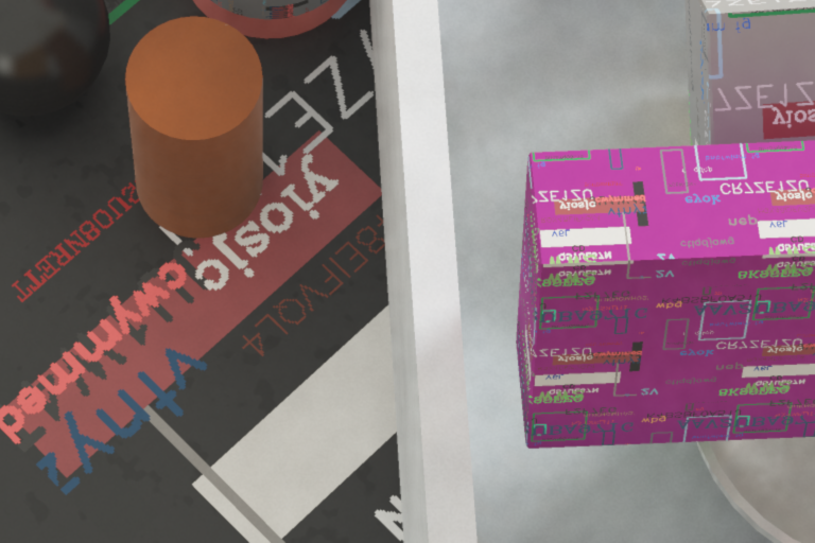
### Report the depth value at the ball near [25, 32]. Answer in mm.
1001 mm.

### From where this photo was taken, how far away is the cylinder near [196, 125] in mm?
958 mm.

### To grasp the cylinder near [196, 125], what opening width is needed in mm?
42 mm.

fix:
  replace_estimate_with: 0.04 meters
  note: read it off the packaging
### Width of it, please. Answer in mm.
40 mm.

